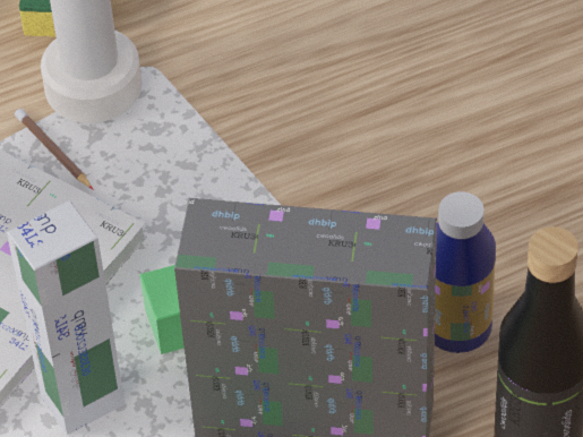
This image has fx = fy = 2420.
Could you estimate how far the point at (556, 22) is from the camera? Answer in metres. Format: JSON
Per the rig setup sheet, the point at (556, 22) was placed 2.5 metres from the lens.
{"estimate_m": 2.5}
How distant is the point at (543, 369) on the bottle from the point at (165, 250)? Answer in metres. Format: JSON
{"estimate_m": 0.5}
